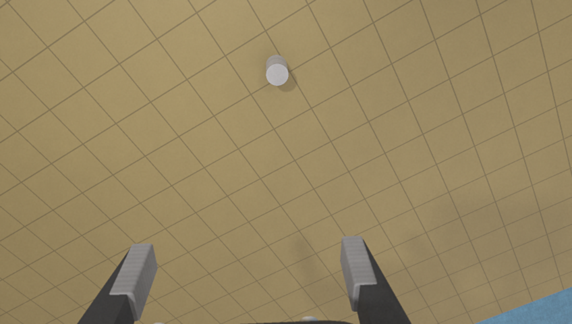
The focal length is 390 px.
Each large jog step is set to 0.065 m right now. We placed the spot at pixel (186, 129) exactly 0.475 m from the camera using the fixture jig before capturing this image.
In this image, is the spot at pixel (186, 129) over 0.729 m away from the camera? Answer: no
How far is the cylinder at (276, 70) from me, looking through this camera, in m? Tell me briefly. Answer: 0.408 m from the camera.
